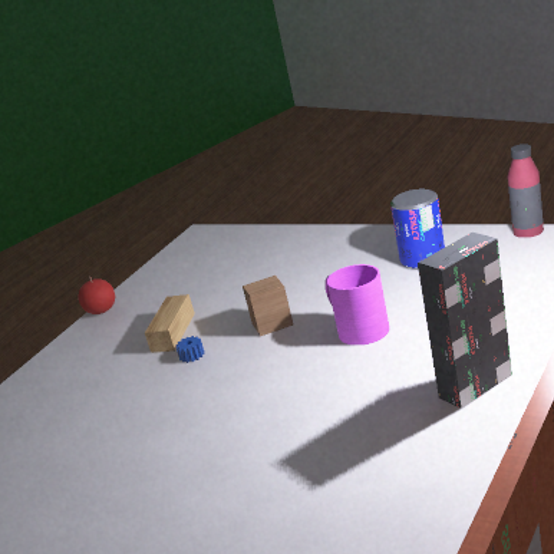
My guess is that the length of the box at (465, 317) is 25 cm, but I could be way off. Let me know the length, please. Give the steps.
Depth: about 110.6 cm
Edge pixels: (456, 241), (474, 400)
Size in the image = sqrt((474 - 456)^2 + (400 - 241)^2) = 160 px
Focal length: about 920 px
True size = depth * size in the image / focal length = 110.6 * 160 / 920 = 19.2 cm
